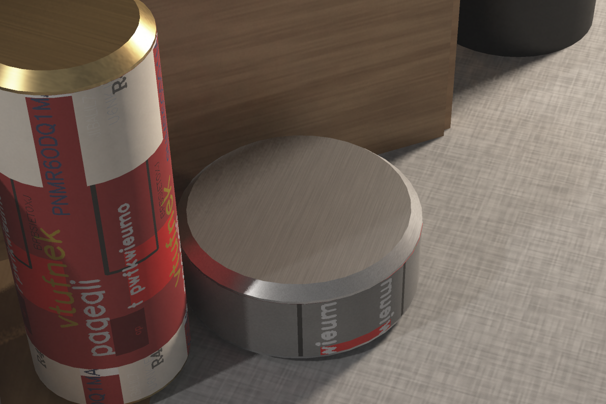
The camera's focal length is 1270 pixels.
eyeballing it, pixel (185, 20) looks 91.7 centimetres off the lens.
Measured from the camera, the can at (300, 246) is 42.1 centimetres away.
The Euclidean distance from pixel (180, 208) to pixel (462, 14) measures 18.3 centimetres.
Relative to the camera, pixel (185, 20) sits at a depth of 43.6 centimetres.
